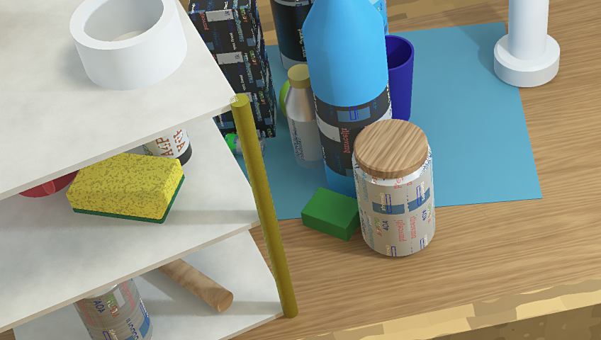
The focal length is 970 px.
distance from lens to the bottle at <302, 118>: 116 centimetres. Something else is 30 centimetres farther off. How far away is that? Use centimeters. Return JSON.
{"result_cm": 146}
